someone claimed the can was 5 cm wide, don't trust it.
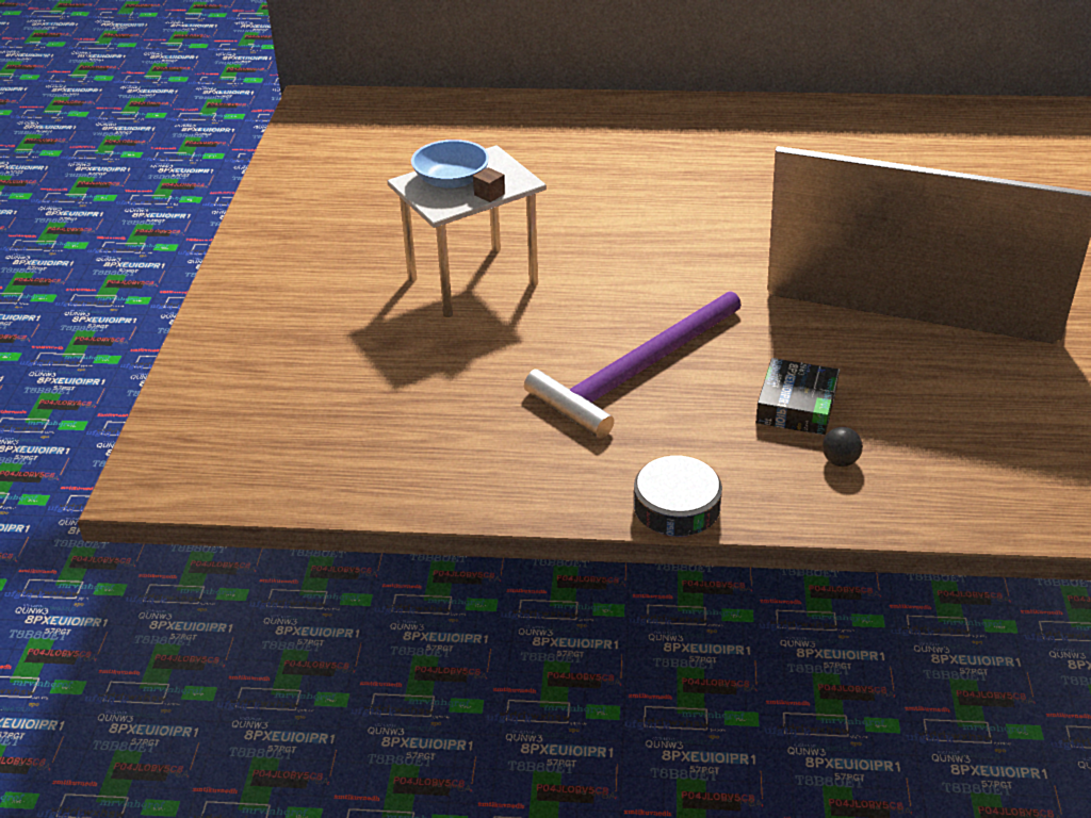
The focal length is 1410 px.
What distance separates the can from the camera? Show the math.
Physical size: about 8.2 cm
Endpoints: (634, 494), (721, 498)
Size in pixels = sqrt((721 - 634)^2 + (498 - 494)^2) = 87 px
Depth = focal length * physical size / size in pixels = 1410 * 8.2 / 87 = 132.9 cm
